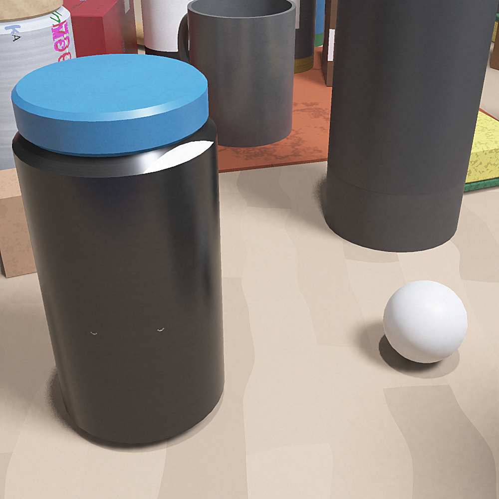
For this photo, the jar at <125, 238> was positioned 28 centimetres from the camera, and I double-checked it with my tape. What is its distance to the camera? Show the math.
Distance ≈ 28.0 cm (your figure)
No estimate is needed, so the answer is 28.0 cm.
